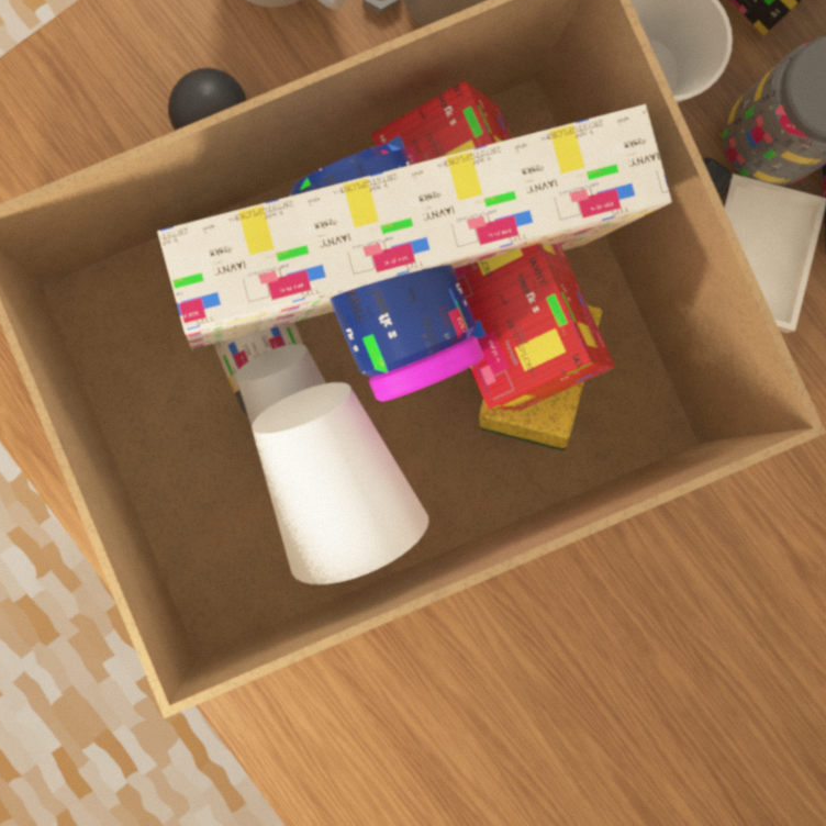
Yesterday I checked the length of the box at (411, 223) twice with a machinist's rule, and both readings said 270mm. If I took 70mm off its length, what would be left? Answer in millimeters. 200mm
